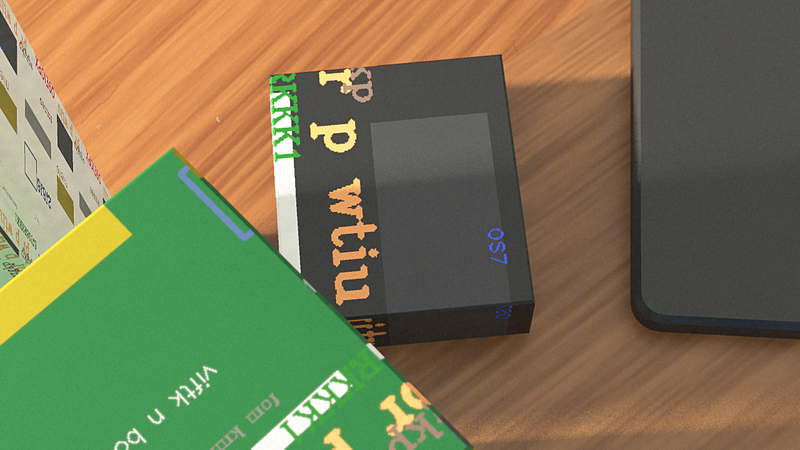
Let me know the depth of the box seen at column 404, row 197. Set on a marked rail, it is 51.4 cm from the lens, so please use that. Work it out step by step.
Depth = 51.4 cm, as given
Answer: 51.4 cm
